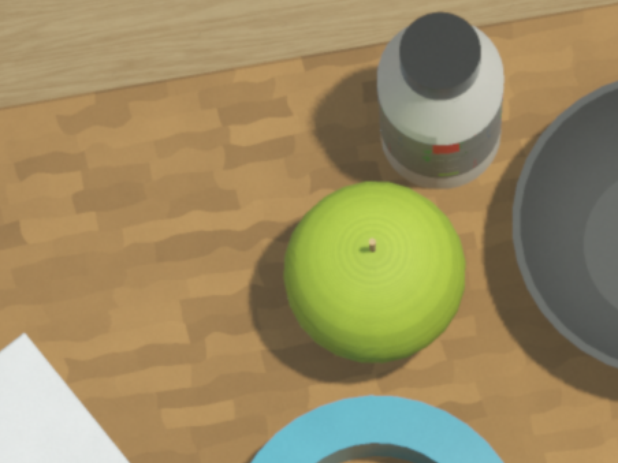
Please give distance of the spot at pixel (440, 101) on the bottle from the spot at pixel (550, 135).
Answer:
6.3 centimeters.
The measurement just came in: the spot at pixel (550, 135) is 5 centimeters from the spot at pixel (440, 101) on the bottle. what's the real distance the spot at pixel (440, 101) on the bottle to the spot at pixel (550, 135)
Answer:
5 centimeters.
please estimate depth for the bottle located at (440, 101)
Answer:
93 centimeters.
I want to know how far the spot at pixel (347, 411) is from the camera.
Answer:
95.1 centimeters.
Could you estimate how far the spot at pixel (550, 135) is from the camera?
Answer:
96.5 centimeters.
